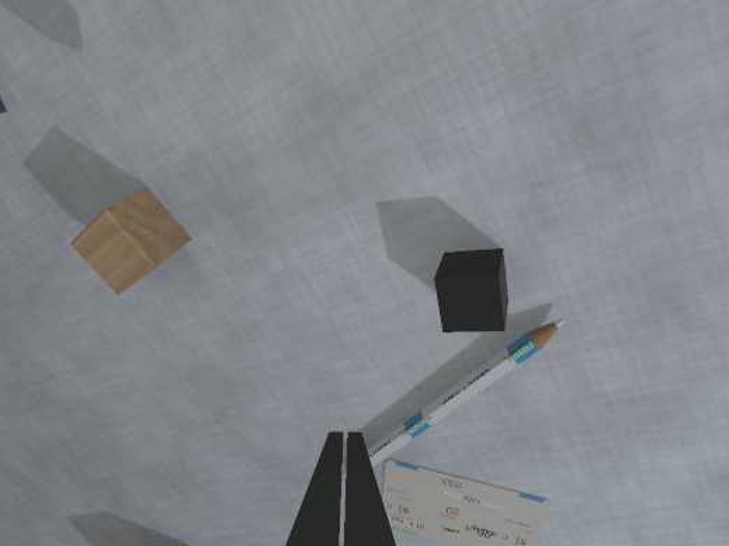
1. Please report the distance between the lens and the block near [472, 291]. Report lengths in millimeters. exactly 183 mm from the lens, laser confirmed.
183 mm
